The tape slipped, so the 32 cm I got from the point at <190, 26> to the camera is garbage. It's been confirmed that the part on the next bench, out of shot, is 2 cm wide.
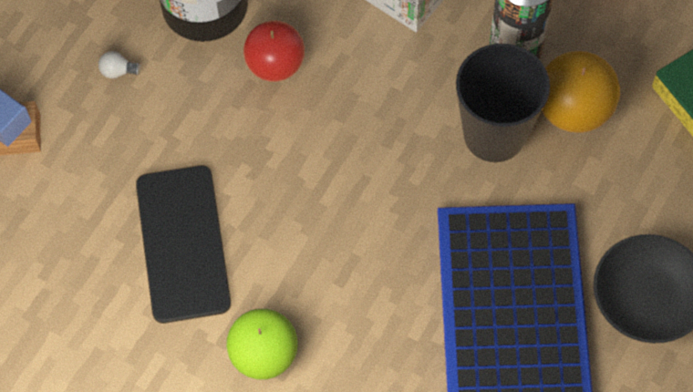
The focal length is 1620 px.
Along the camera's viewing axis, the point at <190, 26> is 159 cm out.
